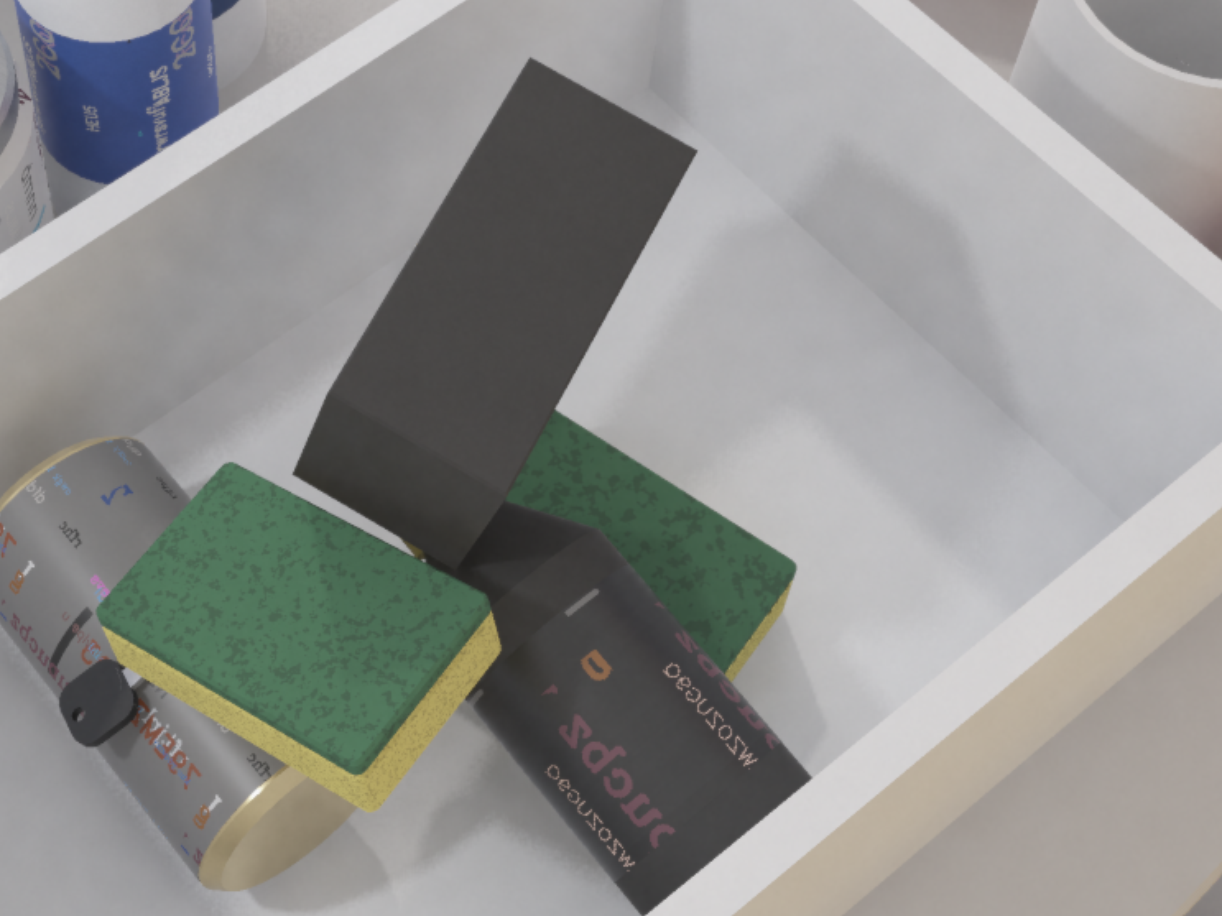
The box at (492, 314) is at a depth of 631 millimetres.
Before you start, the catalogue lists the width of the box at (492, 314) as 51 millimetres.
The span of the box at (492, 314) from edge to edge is 51 millimetres.
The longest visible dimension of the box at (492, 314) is 130 millimetres.
